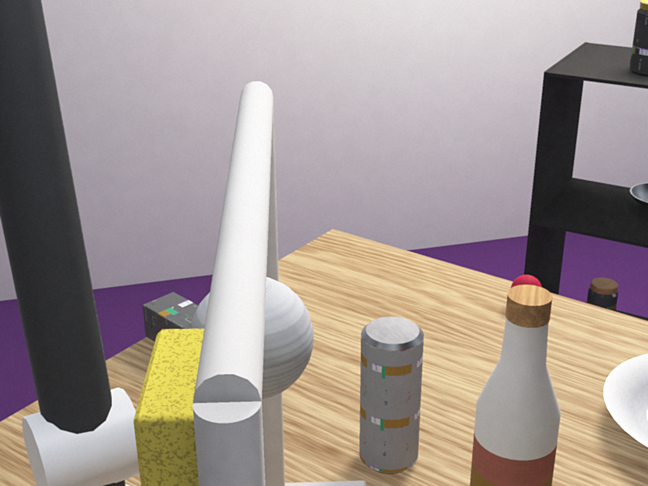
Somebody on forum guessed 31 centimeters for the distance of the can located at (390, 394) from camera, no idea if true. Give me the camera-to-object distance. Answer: approx. 76.2 centimeters
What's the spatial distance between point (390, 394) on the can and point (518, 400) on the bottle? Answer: approx. 15.6 centimeters
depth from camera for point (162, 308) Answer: approx. 99 centimeters
